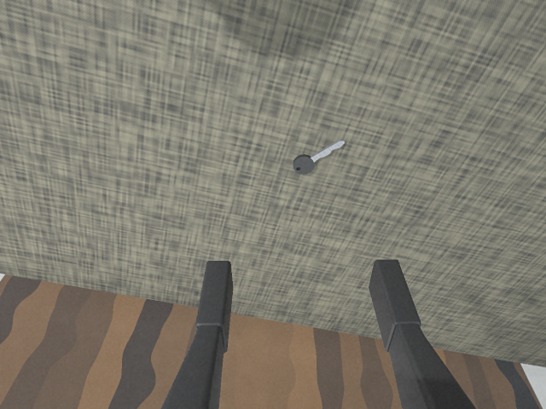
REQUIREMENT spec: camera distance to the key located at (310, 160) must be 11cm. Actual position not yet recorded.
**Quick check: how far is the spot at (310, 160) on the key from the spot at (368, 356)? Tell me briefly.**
About 38.6cm, straight-line.

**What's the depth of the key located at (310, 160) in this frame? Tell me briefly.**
34.1cm, roughly.

